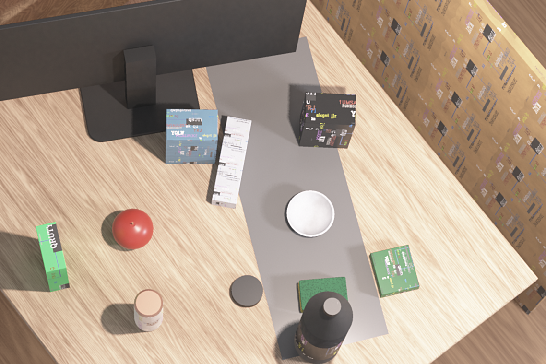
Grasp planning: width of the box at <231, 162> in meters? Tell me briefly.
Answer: I'd say 0.04 meters.
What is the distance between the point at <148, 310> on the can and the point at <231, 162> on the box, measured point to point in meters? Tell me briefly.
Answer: 0.36 meters
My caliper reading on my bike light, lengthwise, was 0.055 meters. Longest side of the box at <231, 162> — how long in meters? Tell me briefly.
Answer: Probably 0.17 meters.
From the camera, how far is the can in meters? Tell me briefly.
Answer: I'd say 3.49 meters.
